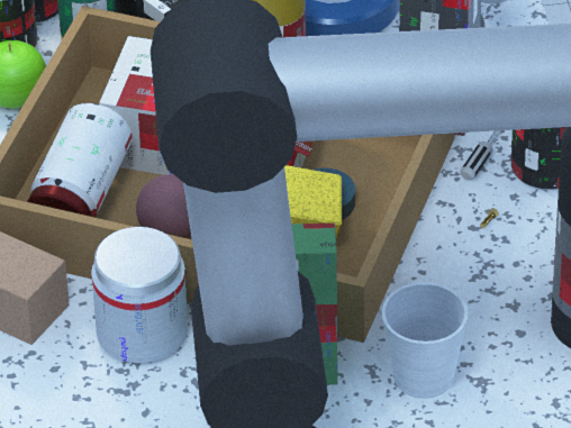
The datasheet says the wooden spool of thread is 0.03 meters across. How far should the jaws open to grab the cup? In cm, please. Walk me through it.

Distance ≈ 296.7 cm
Opposite edges: (387, 340), (461, 340)
Span in pixels = 461 − 387 = 74 px
Focal length ≈ 3230 px
Physical span = distance × span in pixels ÷ focal length = 296.7 × 74 ÷ 3230 = 6.8 cm
